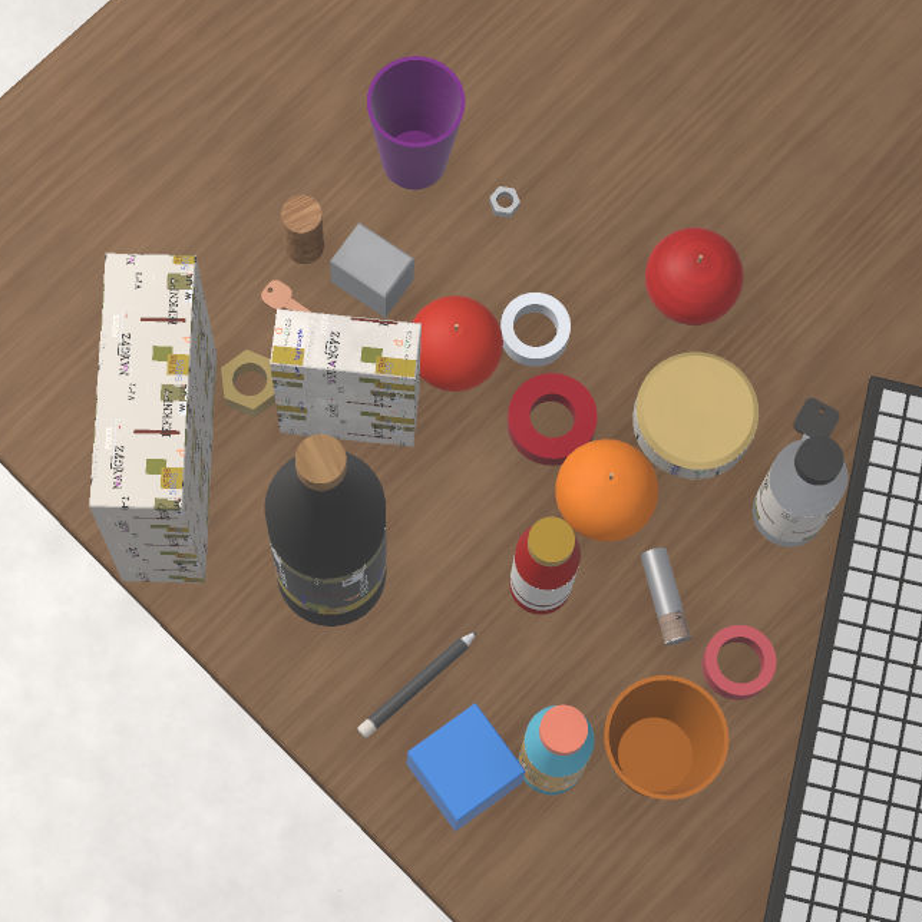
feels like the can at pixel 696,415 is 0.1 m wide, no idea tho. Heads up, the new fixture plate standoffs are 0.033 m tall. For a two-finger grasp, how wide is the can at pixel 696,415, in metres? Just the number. 0.09
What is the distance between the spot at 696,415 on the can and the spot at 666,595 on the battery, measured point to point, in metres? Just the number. 0.13
